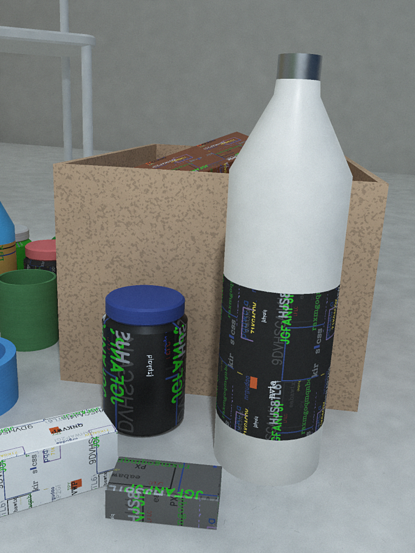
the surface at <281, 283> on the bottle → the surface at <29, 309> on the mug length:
0.35 metres
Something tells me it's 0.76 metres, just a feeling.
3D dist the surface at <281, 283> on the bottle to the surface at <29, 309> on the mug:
0.35 metres
